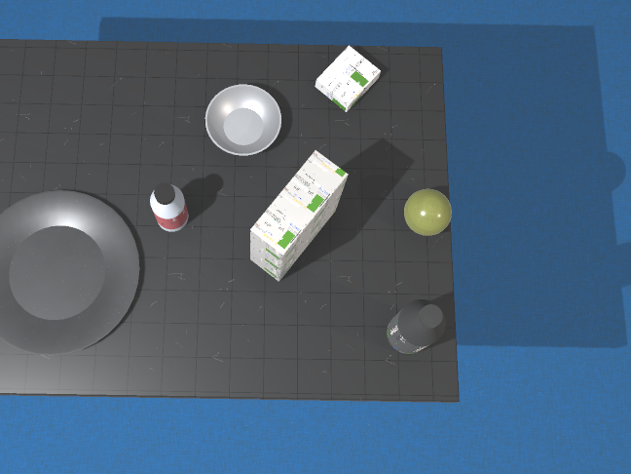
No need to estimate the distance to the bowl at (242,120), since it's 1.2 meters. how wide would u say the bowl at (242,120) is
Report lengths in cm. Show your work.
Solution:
Depth = 120.0 cm (from the question)
Edges: (217, 145), (269, 94)
Apparent size = √((269 − 217)² + (145 − 94)²) = 73 px
Focal length ≈ 840 px
Actual size = depth × apparent size ÷ focal length = 120.0 × 73 ÷ 840 = 10.4 cm
